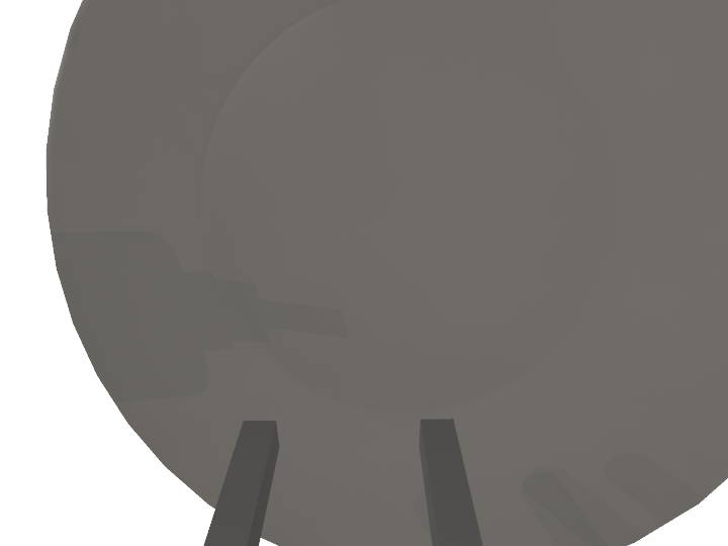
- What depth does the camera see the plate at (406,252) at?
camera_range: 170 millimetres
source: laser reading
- 170 millimetres
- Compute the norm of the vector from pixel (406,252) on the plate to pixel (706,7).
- roughly 110 millimetres
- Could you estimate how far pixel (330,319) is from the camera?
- roughly 181 millimetres
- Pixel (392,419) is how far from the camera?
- roughly 180 millimetres
